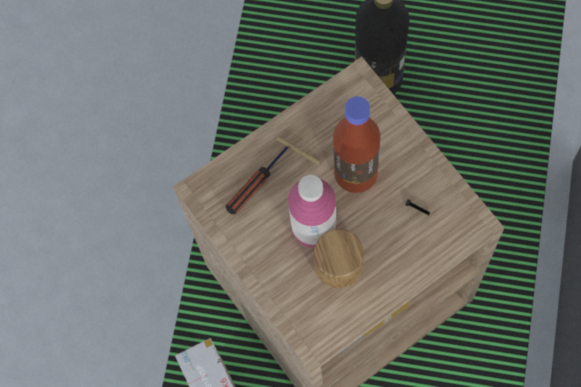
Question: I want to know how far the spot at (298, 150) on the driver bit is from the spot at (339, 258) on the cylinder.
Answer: 0.6 ft.

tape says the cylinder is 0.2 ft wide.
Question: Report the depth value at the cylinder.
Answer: 4.9 ft.

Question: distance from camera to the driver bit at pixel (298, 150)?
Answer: 5.2 ft.

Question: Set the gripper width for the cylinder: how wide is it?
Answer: 0.2 ft.

